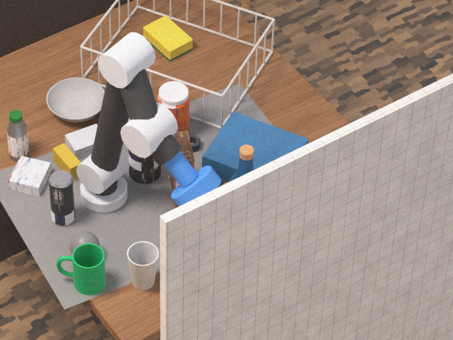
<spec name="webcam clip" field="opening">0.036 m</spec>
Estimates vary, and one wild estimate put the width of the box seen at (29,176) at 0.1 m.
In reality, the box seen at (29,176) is 0.08 m wide.
